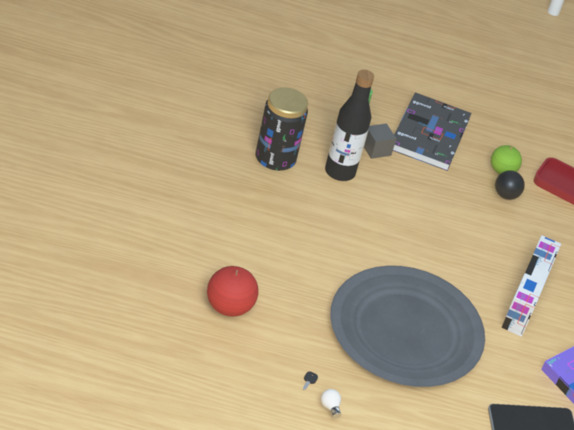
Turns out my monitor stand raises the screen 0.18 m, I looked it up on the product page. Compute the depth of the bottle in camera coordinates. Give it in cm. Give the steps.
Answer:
Actual span ≈ 5.8 cm
Edge pixels: (337, 120), (368, 129)
Span in the image = √((368 - 337)² + (129 - 120)²) = 32 px
Focal length ≈ 1330 px
Distance = focal length · actual span / span in the image = 1330 · 5.8 / 32 = 241.1 cm
